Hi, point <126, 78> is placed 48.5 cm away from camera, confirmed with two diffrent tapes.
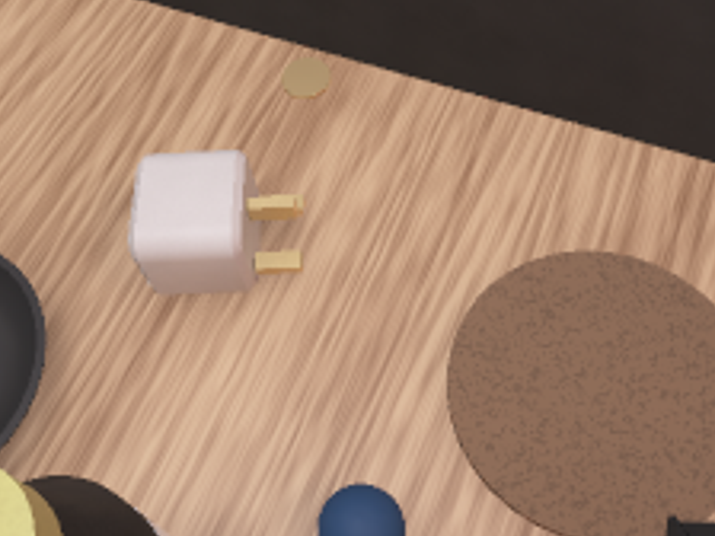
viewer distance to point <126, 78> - 48.5 cm
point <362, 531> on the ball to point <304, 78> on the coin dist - 23.6 cm
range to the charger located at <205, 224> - 38.1 cm
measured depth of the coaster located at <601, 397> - 38.5 cm
